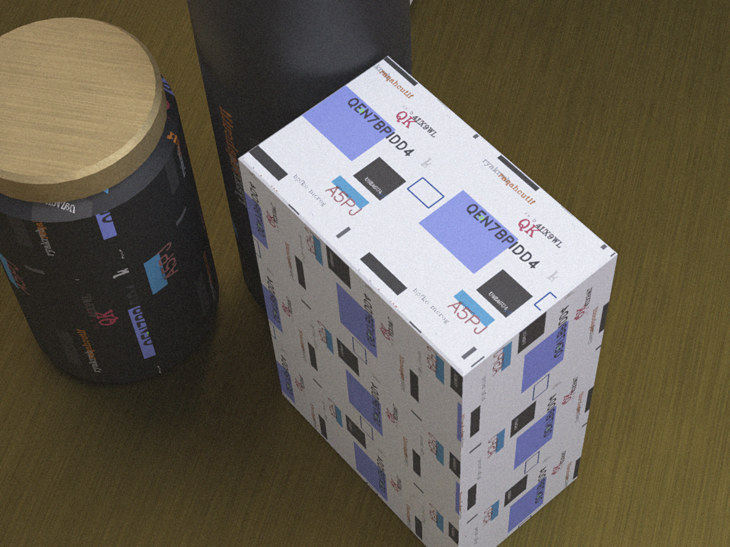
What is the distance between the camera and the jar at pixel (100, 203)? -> 52cm
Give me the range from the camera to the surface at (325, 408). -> 57.8cm
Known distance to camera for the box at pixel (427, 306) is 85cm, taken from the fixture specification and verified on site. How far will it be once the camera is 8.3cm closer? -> 76.7cm
